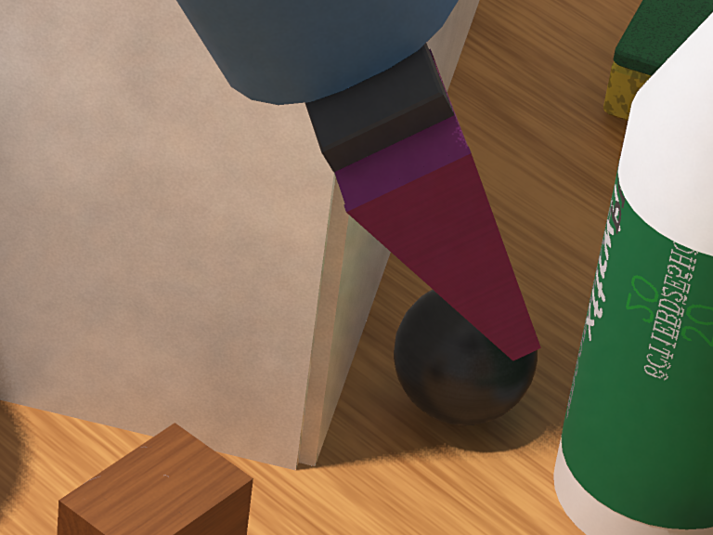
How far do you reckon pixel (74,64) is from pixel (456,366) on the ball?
14.9 cm

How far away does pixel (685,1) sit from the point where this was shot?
97.5 cm

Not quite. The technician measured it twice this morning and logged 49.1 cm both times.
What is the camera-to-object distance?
49.1 cm

